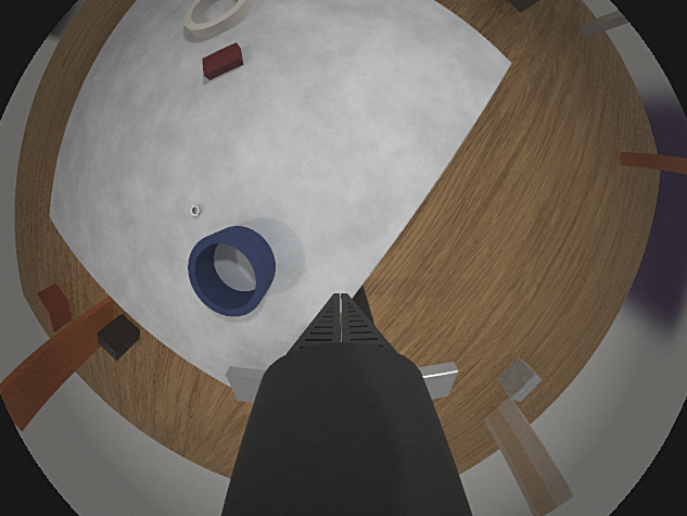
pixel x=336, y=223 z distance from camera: 10in
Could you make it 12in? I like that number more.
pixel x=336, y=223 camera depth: 10in
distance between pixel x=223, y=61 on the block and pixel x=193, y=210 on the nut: 8in
